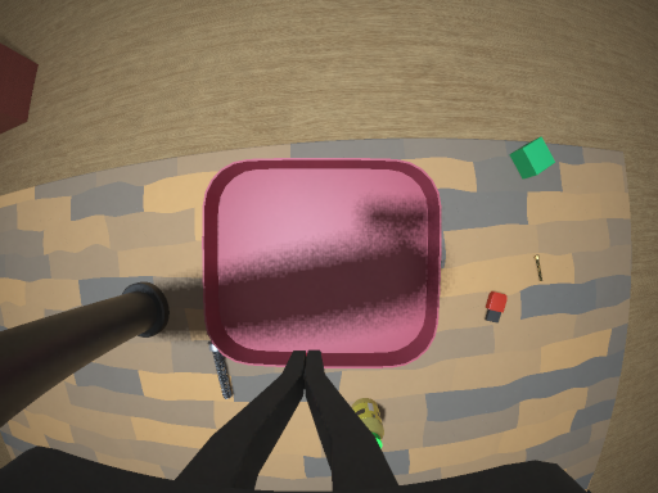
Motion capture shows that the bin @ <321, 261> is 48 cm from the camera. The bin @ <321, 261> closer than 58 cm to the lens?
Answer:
yes
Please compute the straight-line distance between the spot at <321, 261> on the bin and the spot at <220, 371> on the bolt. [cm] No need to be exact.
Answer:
23
